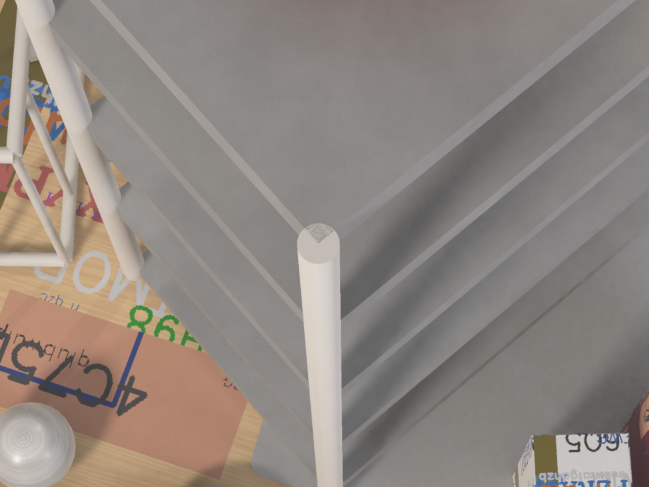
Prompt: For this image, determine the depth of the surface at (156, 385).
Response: 1.22 m

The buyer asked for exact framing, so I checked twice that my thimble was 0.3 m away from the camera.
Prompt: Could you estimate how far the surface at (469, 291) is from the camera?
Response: 1.08 m

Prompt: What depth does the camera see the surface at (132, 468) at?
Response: 1.2 m

